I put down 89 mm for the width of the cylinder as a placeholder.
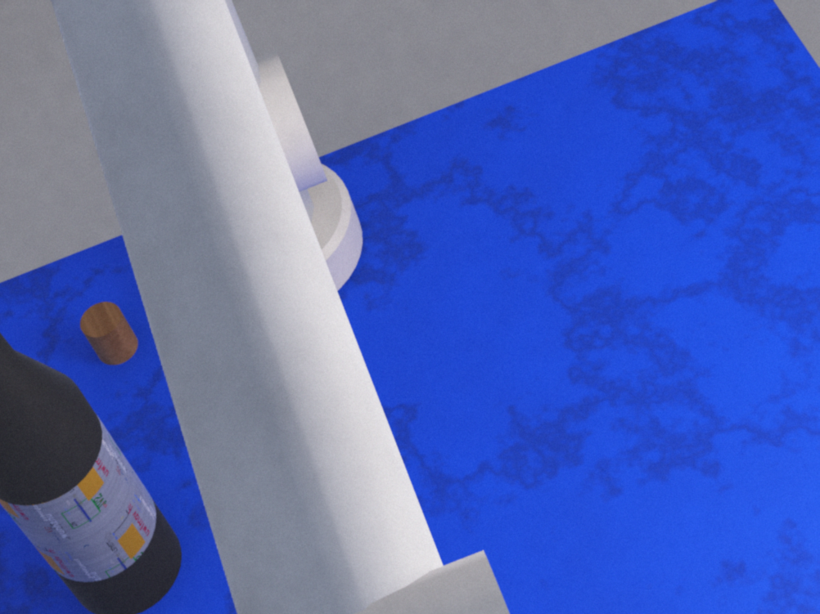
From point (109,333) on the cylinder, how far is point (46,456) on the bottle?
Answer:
195 mm
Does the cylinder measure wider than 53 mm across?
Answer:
No
